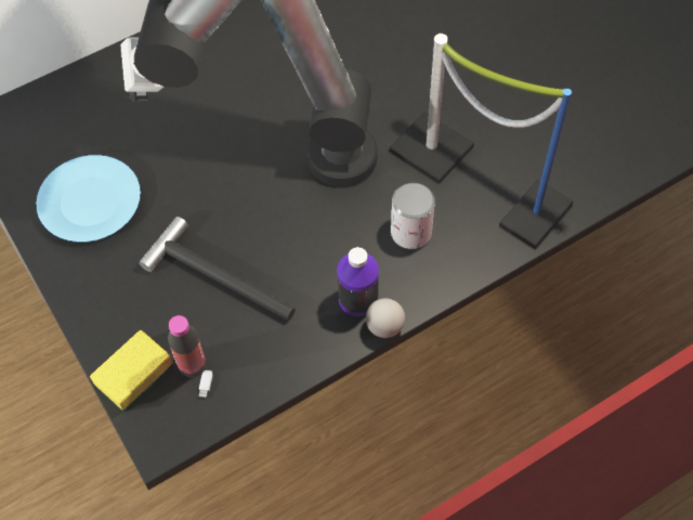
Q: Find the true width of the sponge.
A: 0.08 m
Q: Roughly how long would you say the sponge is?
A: 0.12 m
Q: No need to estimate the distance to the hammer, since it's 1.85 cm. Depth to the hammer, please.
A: Roughly 1.85 m. The 1.85 cm figure must have the wrong number or unit.
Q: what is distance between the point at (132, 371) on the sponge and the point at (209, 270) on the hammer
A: 0.23 m
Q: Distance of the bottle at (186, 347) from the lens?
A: 1.68 m
